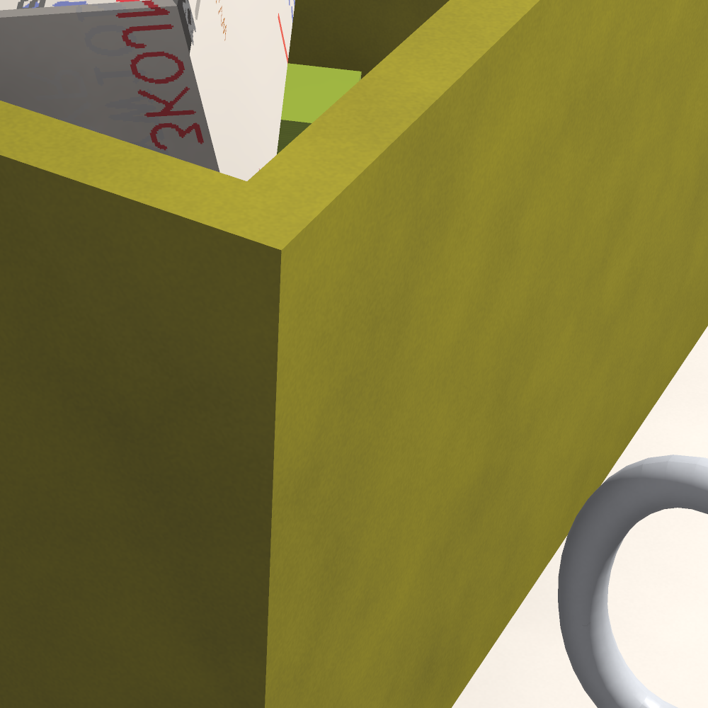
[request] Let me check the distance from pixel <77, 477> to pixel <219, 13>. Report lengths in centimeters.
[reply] 8.3
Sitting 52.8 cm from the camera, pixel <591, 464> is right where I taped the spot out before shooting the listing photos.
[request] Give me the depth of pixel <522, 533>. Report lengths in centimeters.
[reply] 48.5
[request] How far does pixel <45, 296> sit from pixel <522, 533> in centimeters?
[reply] 18.8
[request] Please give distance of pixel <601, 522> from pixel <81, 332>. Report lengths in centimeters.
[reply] 12.9
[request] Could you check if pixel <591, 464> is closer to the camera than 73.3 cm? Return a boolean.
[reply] True
